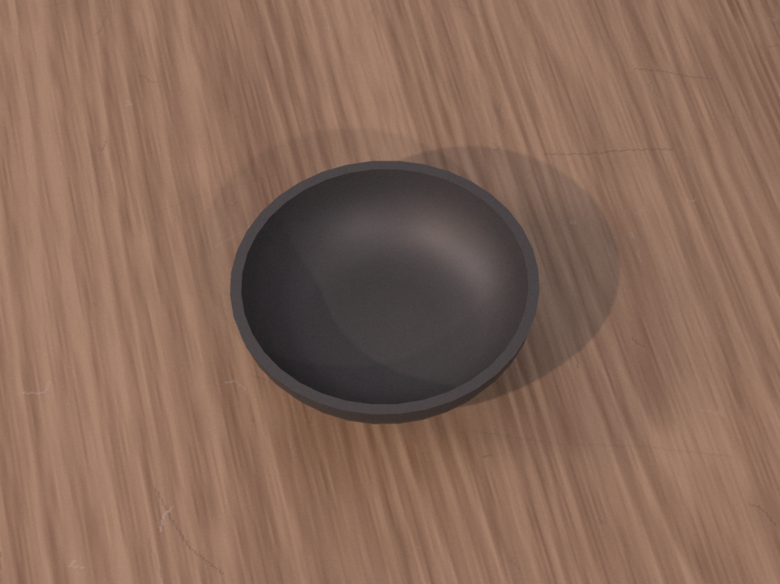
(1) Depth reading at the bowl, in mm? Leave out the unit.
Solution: 590
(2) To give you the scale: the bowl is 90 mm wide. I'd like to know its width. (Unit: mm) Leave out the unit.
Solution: 90
